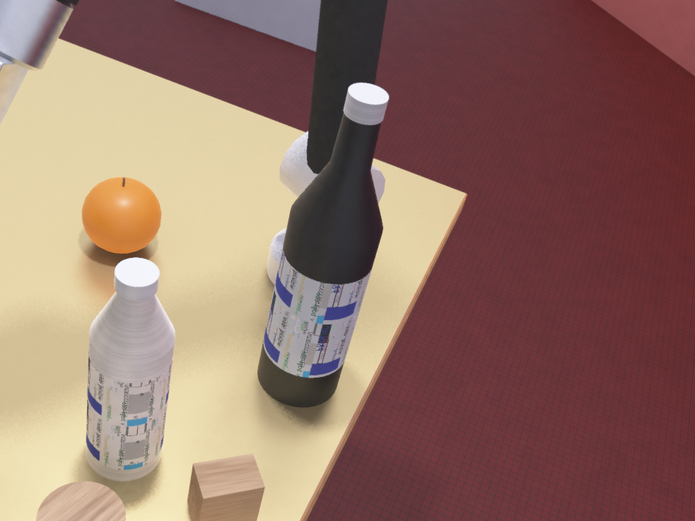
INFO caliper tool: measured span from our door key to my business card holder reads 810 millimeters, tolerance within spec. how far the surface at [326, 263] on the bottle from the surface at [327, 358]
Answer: 109 millimeters
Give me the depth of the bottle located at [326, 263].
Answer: 689 millimeters
